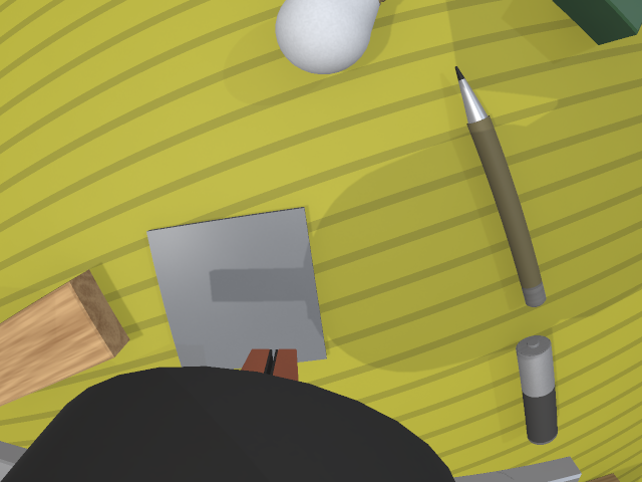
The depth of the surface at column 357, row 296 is 144 mm.
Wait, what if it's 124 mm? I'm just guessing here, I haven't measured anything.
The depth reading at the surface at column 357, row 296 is 144 mm.
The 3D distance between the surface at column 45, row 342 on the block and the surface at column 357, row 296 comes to 119 mm.
